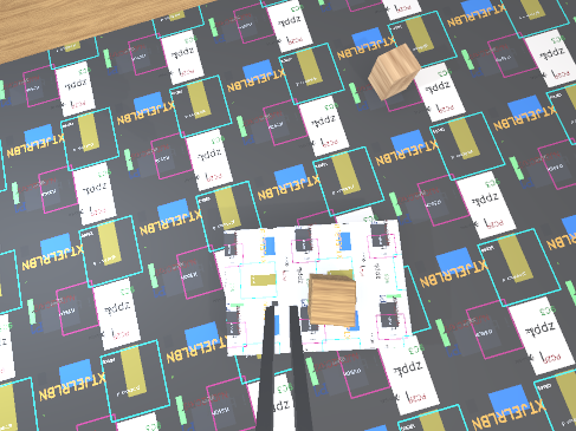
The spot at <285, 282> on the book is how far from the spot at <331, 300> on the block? 7 cm
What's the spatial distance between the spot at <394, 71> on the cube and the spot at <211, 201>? 30 cm
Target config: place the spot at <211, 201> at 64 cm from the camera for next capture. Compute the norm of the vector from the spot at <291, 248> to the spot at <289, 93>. 23 cm
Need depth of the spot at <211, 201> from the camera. 32 cm
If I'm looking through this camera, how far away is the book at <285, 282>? 27 cm
